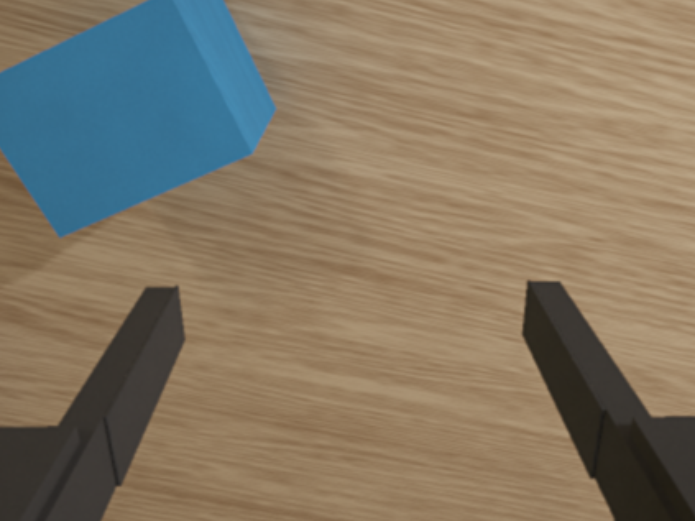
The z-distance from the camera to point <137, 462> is 34.3cm.
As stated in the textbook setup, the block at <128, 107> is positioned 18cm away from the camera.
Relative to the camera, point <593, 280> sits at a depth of 27.5cm.
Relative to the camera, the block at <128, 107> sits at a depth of 18cm.
